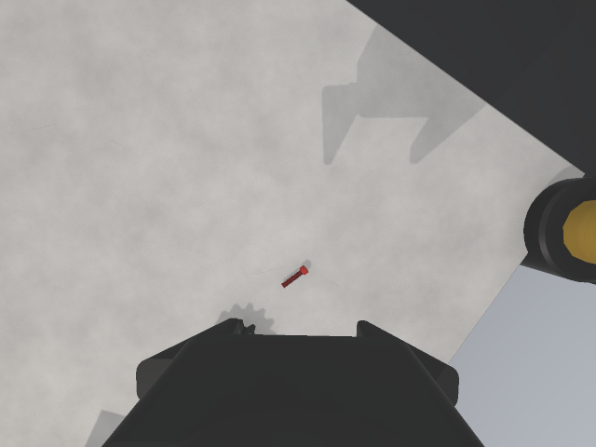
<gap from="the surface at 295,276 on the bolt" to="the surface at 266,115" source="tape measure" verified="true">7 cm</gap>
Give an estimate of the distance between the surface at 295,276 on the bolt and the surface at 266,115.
7 cm.
